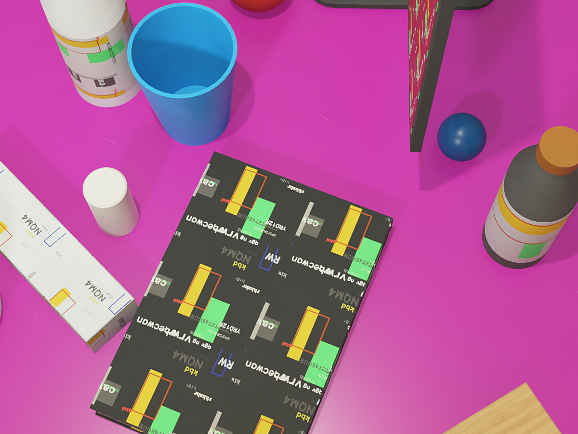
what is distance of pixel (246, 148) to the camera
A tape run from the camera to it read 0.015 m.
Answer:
It looks closer to 0.878 m, so I'd double-check that 0.015 m.
